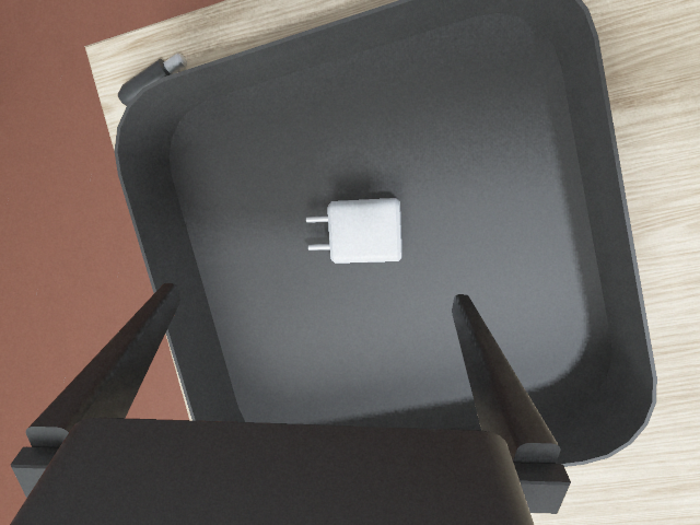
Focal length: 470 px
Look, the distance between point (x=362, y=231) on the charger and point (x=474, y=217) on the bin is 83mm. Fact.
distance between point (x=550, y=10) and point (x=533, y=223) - 137mm.
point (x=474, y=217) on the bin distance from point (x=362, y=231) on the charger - 83mm.
